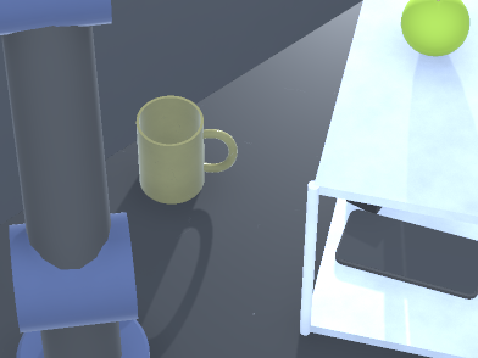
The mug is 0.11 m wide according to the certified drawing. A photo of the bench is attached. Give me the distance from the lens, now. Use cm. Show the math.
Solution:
Physical size: about 11.0 cm (given)
Opposite edges: (138, 114), (204, 181)
Apparent size = sqrt((204 - 138)^2 + (181 - 114)^2) = 94 px
Focal length: about 1640 px
Distance = focal length * physical size / apparent size = 1640 * 11.0 / 94 = 191.9 cm
